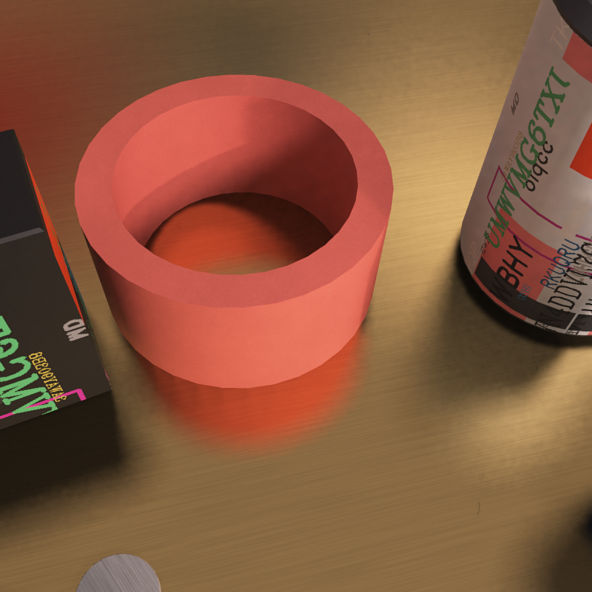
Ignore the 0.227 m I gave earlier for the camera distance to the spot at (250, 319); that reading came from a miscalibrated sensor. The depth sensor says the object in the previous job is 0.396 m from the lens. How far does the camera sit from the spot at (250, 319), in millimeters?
190 mm
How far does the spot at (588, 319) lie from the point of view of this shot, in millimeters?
226 mm
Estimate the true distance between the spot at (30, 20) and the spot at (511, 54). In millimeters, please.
234 mm
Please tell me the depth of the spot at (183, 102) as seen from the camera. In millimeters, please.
231 mm
